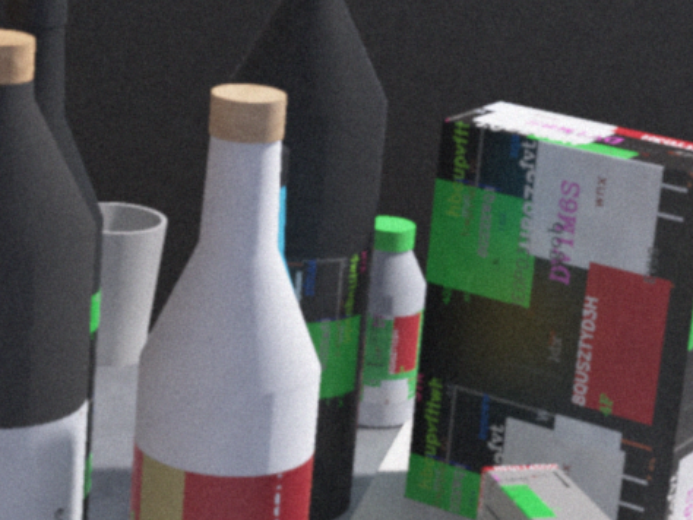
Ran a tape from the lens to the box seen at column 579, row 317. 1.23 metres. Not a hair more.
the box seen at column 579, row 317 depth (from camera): 1.23 metres.
